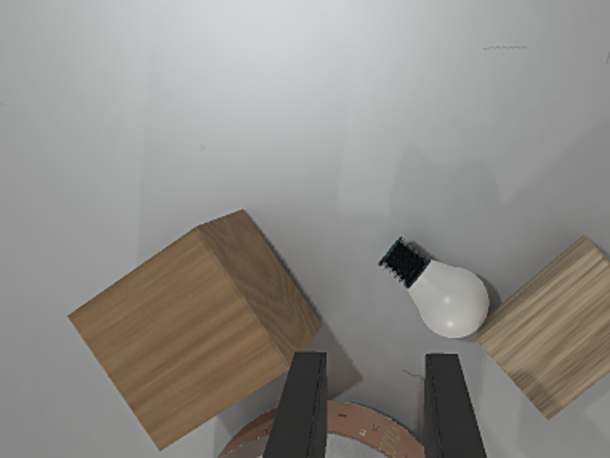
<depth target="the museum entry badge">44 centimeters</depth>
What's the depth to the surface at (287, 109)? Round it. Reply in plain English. The depth is 25 centimeters.
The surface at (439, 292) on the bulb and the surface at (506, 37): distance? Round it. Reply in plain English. Around 8 centimeters, point to point.
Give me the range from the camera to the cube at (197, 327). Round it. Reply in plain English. Looks like 22 centimeters.
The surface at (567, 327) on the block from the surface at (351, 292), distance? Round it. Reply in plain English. That's roughly 7 centimeters.
